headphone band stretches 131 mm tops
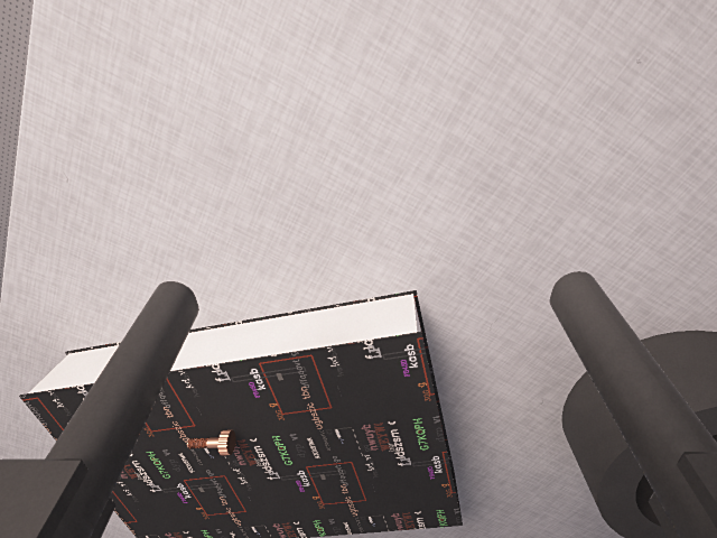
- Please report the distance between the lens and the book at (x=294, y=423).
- 212 mm
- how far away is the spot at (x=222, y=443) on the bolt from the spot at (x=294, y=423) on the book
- 36 mm
